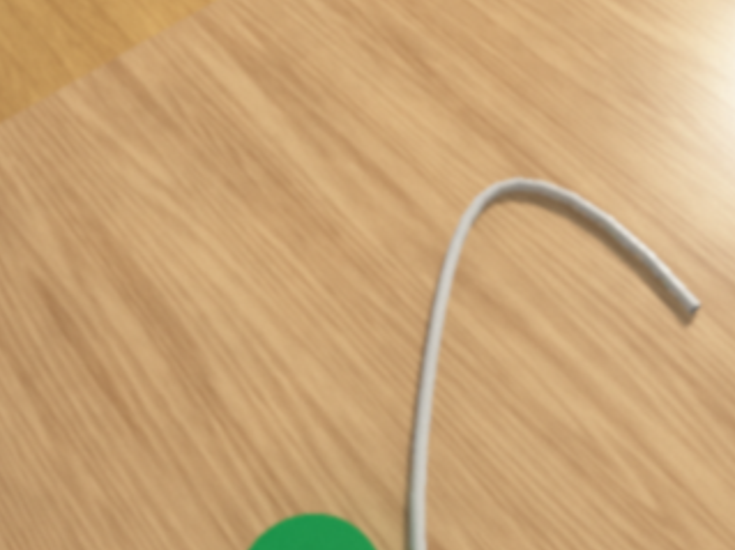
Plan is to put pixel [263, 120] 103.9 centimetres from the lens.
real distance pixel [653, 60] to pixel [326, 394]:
22.8 centimetres.
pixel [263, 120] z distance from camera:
42.9 centimetres.
